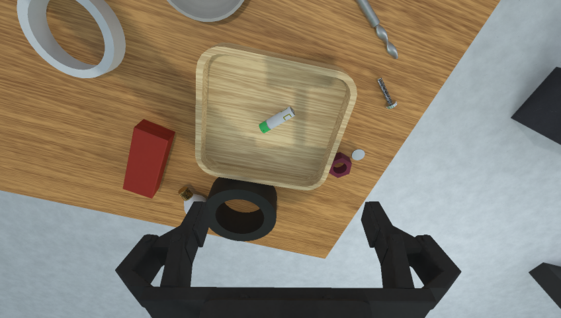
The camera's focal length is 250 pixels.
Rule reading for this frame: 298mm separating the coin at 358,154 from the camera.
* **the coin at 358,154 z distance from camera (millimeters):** 298
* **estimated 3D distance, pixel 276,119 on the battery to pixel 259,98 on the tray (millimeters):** 29
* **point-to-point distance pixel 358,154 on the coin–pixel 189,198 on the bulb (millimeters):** 218
